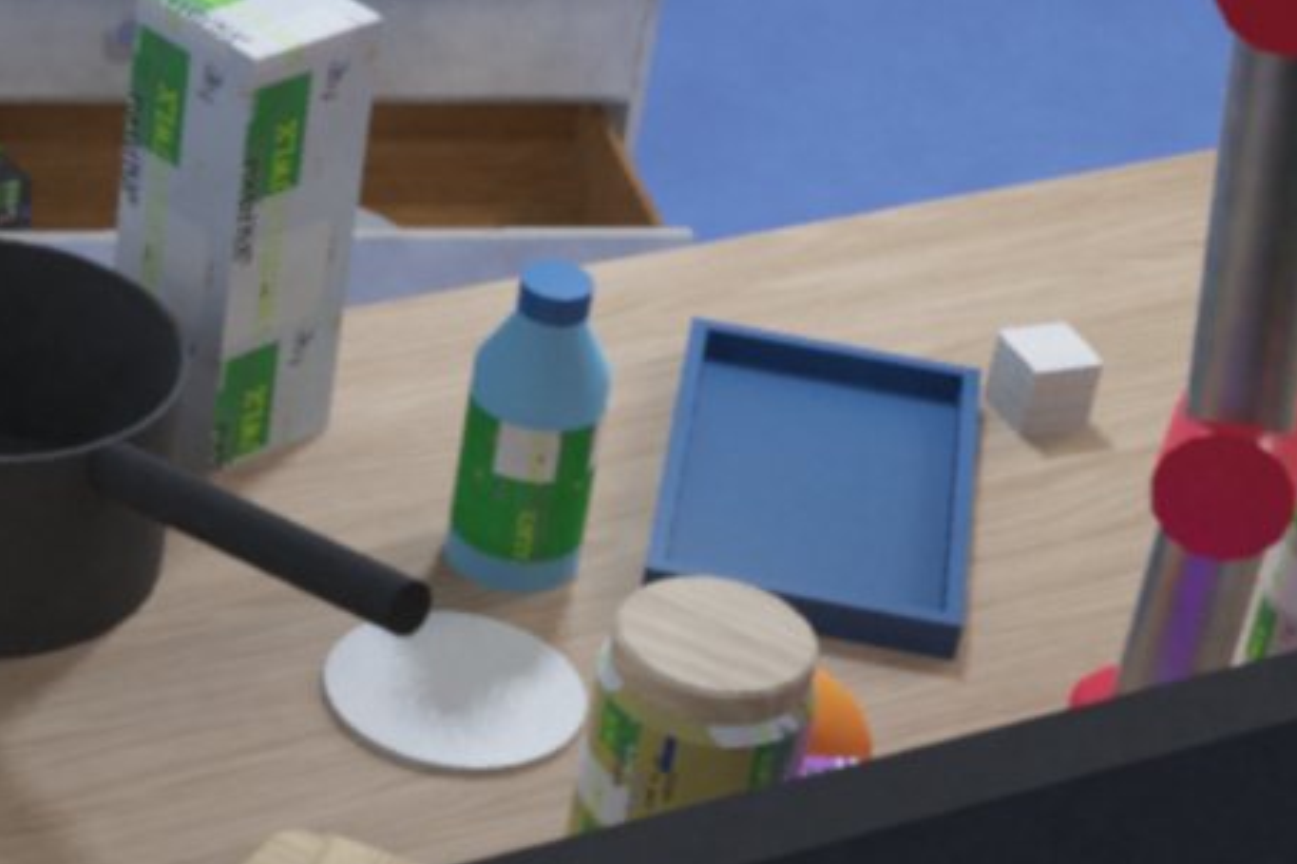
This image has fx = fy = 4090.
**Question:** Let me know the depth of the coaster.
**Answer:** 1.62m

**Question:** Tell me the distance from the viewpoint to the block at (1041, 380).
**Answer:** 1.81m

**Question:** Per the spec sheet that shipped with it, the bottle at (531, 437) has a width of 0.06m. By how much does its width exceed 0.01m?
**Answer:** 0.05m

